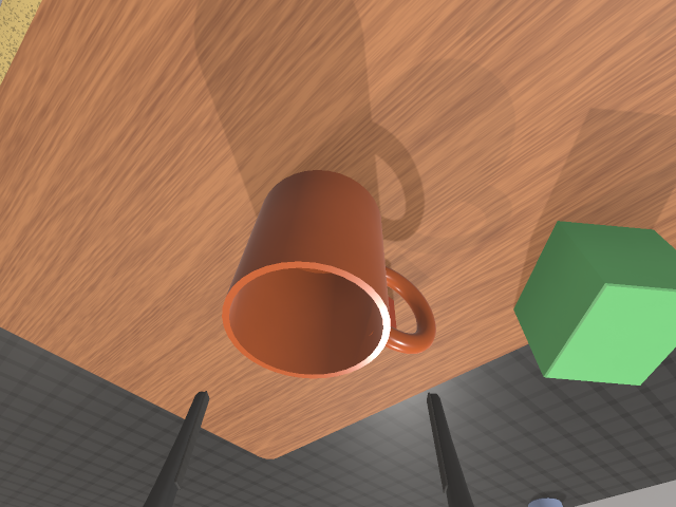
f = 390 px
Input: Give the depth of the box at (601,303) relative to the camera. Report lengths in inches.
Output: About 7.1 inches.
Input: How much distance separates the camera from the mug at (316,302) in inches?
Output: About 8.7 inches.
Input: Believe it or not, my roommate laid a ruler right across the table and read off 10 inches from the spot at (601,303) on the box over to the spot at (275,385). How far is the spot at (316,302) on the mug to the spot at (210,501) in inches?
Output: About 16.7 inches.
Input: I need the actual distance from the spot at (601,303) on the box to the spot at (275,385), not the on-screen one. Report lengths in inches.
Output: 10 inches.
